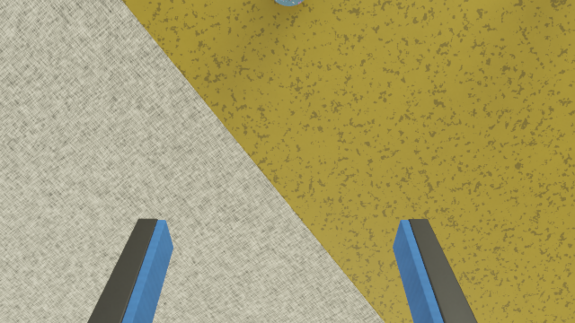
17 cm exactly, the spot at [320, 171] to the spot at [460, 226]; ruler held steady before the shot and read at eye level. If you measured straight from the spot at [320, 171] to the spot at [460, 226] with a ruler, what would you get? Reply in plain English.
The answer is 17 cm.
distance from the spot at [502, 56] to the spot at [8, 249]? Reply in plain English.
It comes to 150.1 cm.
